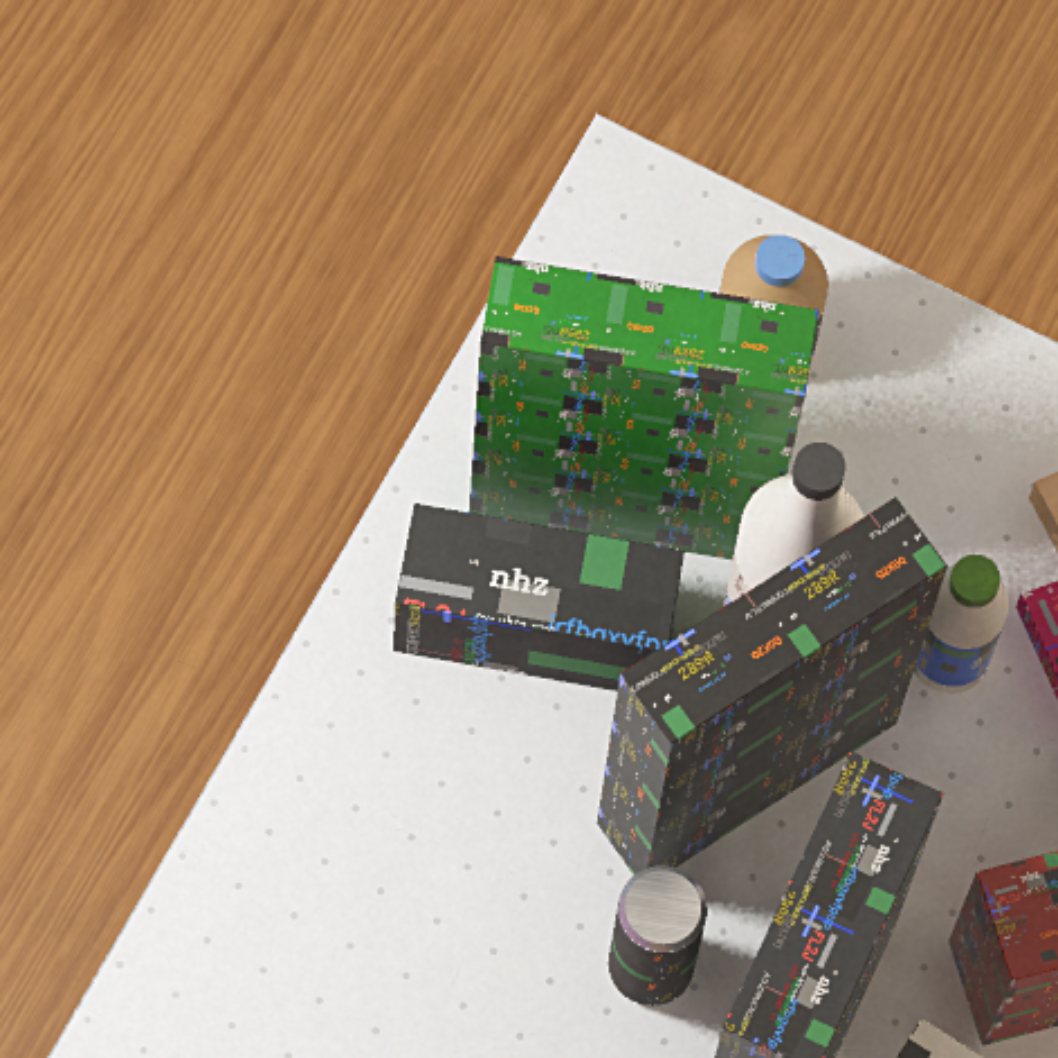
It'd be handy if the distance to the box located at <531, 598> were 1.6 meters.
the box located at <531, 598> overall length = 0.17 meters
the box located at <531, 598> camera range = 3.24 meters
